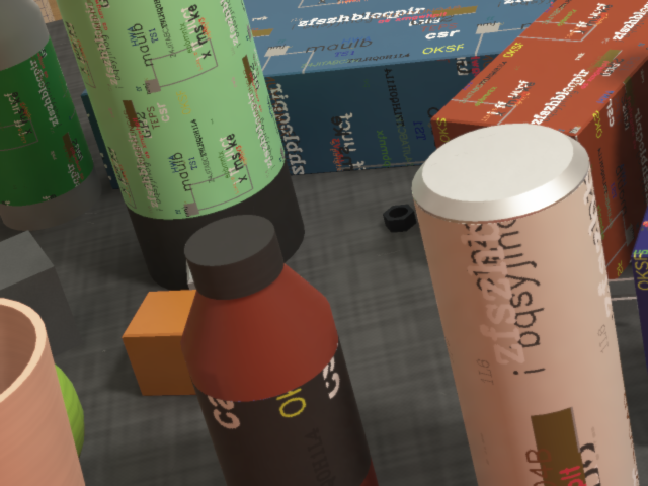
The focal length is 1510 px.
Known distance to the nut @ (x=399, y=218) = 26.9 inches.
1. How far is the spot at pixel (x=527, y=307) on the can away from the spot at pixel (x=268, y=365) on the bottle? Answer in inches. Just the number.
3.5
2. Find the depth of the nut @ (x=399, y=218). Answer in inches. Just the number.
26.9
